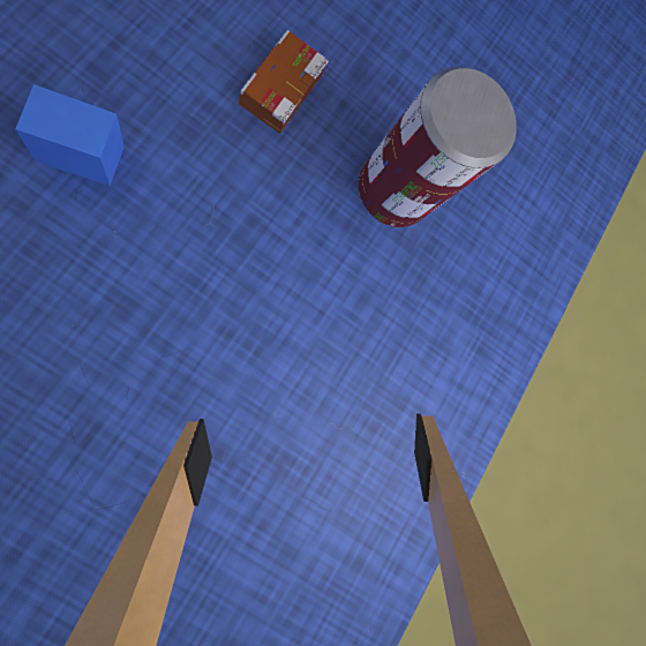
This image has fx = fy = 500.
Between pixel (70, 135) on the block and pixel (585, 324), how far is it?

Approximately 120.6 cm.

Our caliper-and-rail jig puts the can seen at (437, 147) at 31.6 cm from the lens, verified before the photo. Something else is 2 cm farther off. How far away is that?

33.6 cm.

